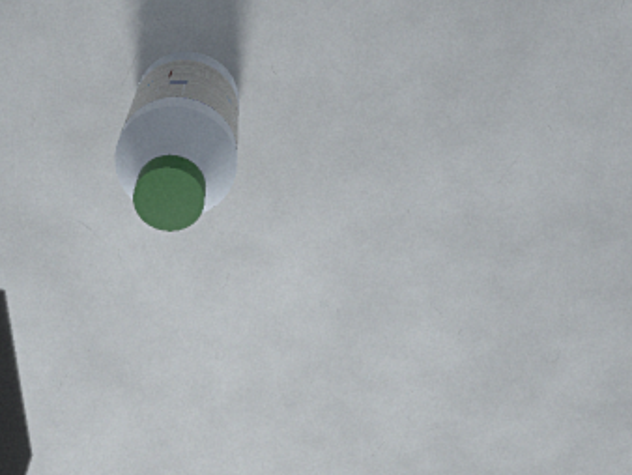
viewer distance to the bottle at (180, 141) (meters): 0.341
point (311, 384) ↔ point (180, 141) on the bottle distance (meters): 0.247
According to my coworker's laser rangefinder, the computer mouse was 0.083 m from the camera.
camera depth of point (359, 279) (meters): 0.5
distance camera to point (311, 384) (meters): 0.538
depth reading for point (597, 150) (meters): 0.468
